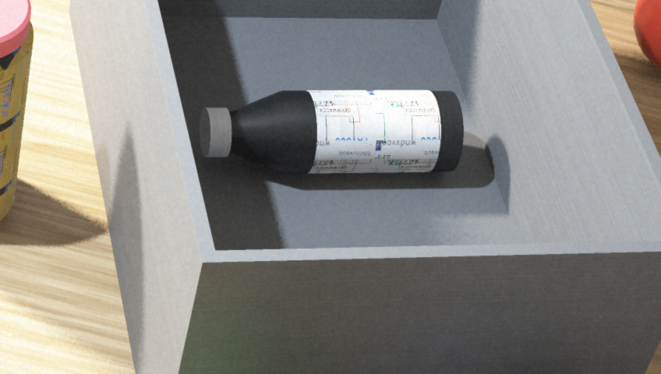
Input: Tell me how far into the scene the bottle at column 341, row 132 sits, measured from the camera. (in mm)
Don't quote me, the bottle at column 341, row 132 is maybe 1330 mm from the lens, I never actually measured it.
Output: About 1224 mm.
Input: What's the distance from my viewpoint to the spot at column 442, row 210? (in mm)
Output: About 1255 mm.
